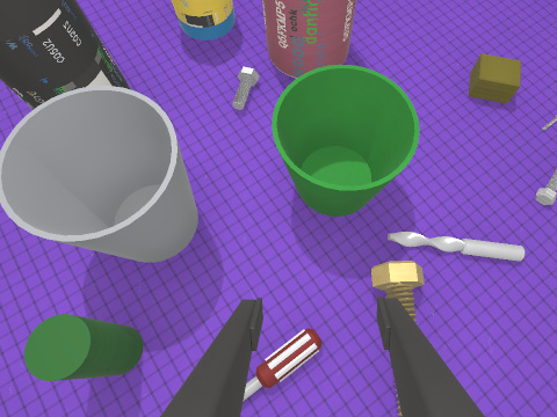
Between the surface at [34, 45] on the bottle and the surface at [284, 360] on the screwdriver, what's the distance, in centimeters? The surface at [34, 45] on the bottle and the surface at [284, 360] on the screwdriver are 24.1 centimeters apart.
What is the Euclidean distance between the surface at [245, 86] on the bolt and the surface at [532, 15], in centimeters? The 3D distance between the surface at [245, 86] on the bolt and the surface at [532, 15] comes to 29.2 centimeters.
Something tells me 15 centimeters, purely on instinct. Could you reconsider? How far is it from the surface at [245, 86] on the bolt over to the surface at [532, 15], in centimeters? The straight-line distance between the surface at [245, 86] on the bolt and the surface at [532, 15] is 29.2 centimeters.
